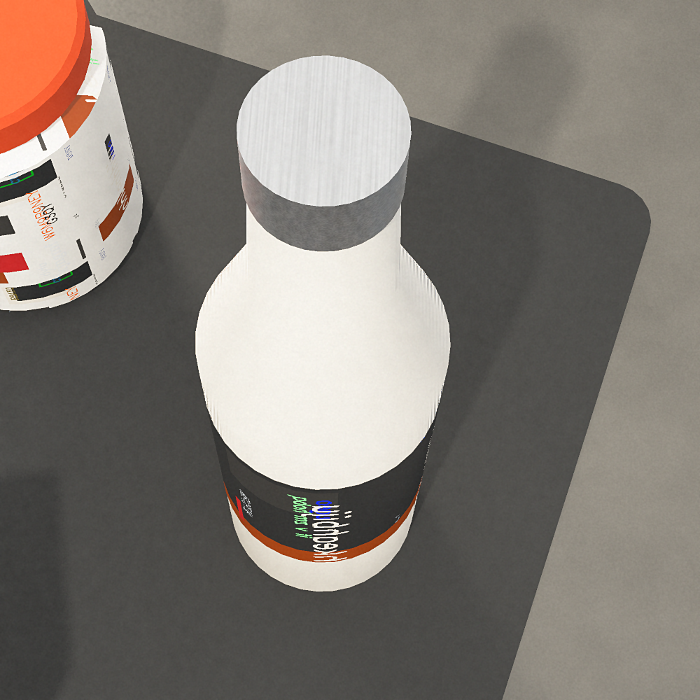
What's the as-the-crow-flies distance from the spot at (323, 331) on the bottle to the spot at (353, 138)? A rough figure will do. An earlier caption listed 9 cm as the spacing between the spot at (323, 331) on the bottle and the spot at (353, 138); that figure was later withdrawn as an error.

A string stretched from the spot at (323, 331) on the bottle to the spot at (353, 138) would measure 5 cm.

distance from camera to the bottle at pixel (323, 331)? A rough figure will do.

The range from the camera to the bottle at pixel (323, 331) is 27 cm.

